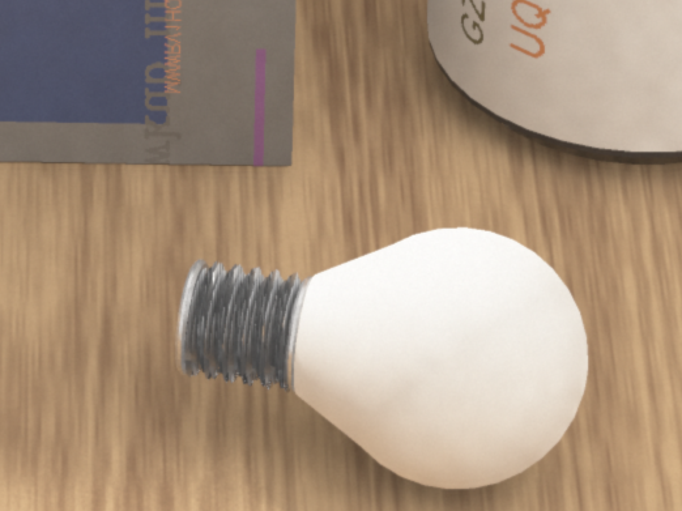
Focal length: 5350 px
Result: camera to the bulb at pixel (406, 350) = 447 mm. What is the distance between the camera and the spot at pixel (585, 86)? 491 mm
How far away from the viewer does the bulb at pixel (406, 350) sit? 447 mm
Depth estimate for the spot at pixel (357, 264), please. 455 mm
